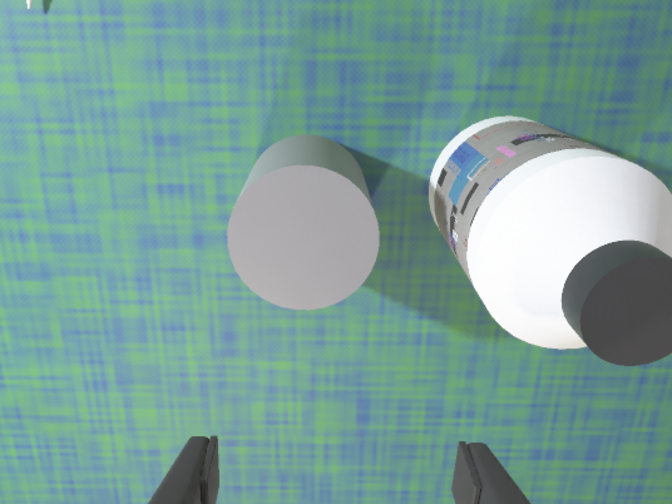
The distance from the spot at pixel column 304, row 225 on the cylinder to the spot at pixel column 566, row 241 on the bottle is 9 centimetres.
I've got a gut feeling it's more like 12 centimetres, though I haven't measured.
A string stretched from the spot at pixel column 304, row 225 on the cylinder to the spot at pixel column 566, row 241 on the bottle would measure 9 centimetres.
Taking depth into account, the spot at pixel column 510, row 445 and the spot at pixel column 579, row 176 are 19 centimetres apart.
